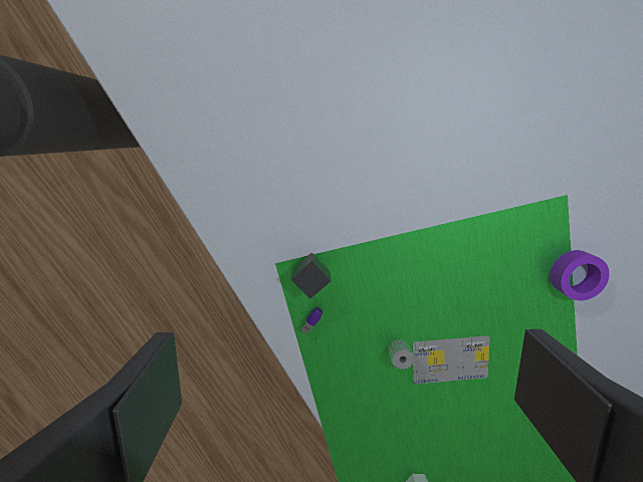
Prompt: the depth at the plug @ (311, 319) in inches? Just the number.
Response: 15.7

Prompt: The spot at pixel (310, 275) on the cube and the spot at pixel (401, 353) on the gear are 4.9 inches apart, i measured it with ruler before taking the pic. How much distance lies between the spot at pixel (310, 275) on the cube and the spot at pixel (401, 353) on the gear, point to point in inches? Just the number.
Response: 4.9

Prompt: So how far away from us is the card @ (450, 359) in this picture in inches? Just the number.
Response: 15.9

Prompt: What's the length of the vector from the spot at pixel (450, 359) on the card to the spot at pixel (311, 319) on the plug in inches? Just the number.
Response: 6.2

